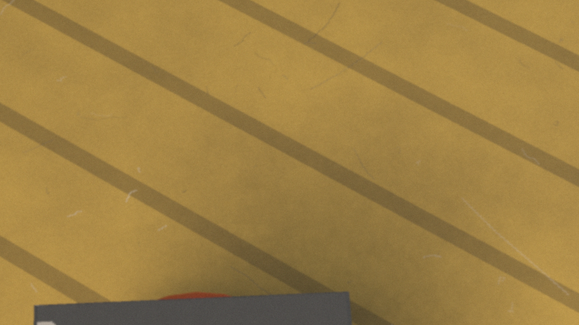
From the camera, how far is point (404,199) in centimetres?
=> 65.7 cm.
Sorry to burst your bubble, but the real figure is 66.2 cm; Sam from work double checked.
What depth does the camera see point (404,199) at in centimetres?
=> 66.2 cm.
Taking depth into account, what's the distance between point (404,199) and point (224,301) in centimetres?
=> 22.9 cm.
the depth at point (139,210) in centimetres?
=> 65.9 cm.
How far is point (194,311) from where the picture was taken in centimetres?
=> 43.7 cm.
